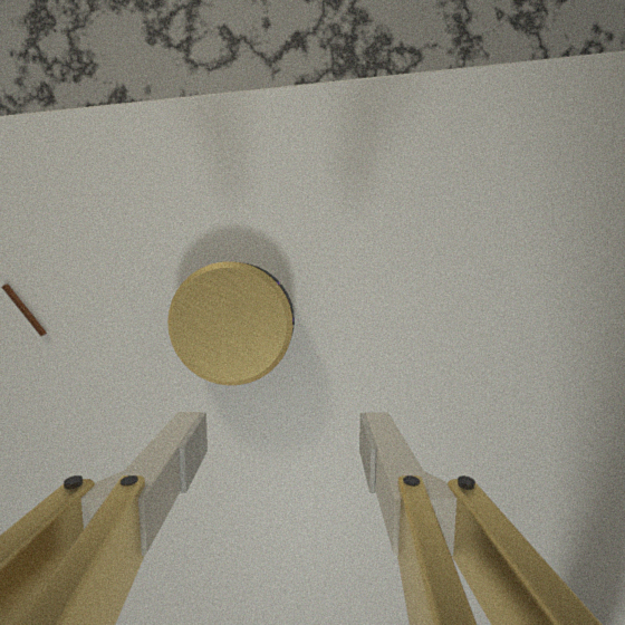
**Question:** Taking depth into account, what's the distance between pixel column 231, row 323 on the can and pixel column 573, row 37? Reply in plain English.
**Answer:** Roughly 1.1 m in a straight line.

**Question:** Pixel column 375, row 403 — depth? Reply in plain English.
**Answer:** That's 0.31 m.

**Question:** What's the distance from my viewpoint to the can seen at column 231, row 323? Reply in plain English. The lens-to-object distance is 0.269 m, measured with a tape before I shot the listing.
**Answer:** 0.269 m.

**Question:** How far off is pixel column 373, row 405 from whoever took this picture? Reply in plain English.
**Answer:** The camera is 0.311 m from pixel column 373, row 405.

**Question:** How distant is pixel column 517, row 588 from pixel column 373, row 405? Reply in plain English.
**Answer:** Straight line: 0.231 m.

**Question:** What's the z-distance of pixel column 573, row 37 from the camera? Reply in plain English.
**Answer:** Depth: 0.907 m.

